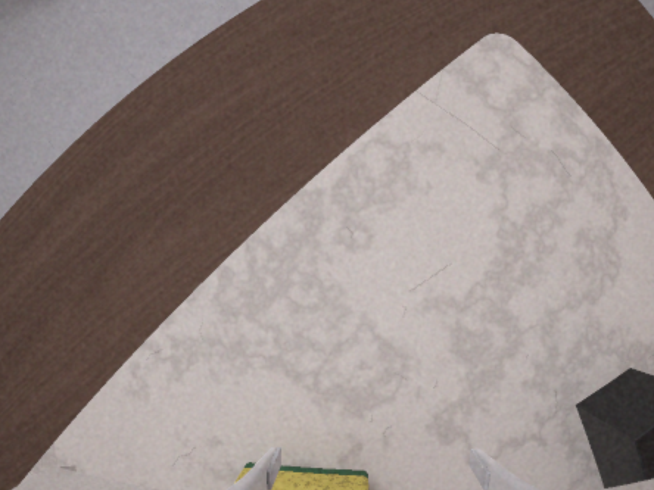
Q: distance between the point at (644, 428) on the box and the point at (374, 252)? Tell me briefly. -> About 15.2 centimeters.
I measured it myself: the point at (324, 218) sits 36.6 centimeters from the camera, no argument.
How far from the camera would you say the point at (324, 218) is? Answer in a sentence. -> No need to estimate: it's 36.6 centimeters.
